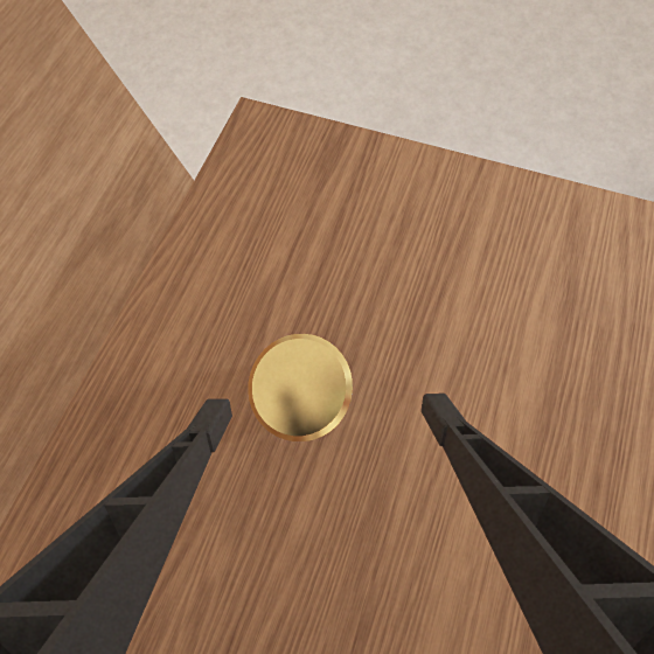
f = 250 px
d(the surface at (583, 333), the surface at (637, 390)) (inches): 2.8
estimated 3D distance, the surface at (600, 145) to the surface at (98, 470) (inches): 69.2
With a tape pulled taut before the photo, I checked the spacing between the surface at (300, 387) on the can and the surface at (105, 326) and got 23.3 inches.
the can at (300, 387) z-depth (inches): 5.6
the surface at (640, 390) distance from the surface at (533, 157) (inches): 43.4
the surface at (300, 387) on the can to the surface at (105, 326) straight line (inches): 23.3
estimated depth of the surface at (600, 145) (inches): 36.8
